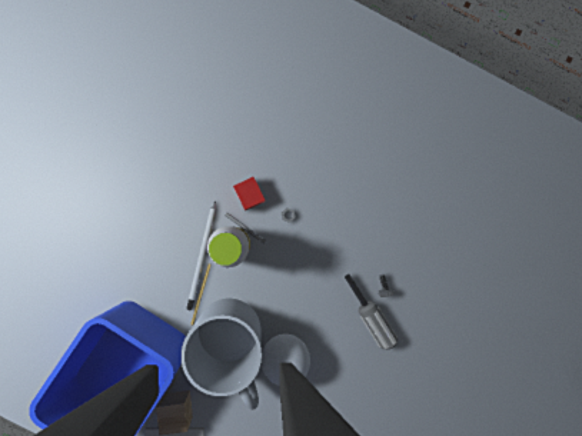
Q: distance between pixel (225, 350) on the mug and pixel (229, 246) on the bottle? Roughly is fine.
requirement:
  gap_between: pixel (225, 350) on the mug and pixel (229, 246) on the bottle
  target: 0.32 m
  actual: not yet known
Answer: 0.17 m
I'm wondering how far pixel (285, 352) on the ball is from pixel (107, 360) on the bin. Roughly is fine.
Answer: 0.22 m
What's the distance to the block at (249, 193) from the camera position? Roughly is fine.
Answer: 0.4 m
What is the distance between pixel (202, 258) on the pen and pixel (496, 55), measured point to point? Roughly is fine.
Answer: 1.6 m
